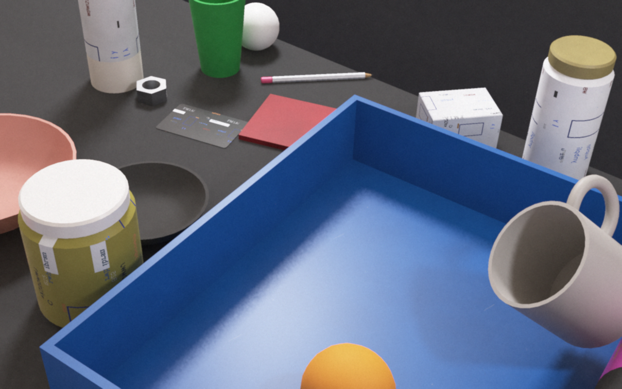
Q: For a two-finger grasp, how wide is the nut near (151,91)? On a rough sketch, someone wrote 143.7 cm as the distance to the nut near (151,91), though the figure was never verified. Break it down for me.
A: Distance ≈ 94.4 cm
Edge pixels: (137, 92), (166, 90)
Apparent size = √((166 − 137)² + (92 − 90)²) = 29 px
Focal length ≈ 850 px
Actual size = distance × apparent size ÷ focal length = 94.4 × 29 ÷ 850 = 3.2 cm
